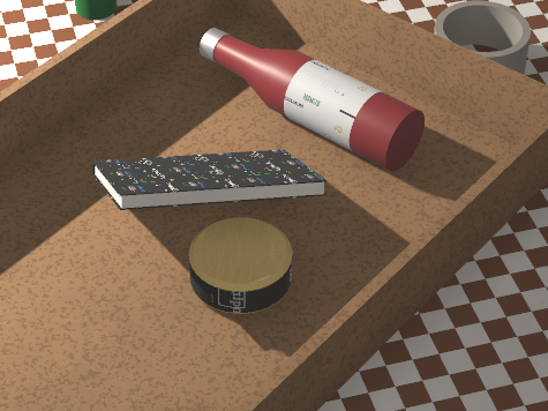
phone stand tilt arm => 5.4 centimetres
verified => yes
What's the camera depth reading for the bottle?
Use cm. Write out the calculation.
Real size ≈ 5.8 cm
Opposite edges: (295, 120), (323, 63)
Size in the image = √((323 − 295)² + (120 − 63)²) = 64 px
Focal length ≈ 1460 px
Depth = focal length × real size / size in the image = 1460 × 5.8 / 64 = 132.3 cm
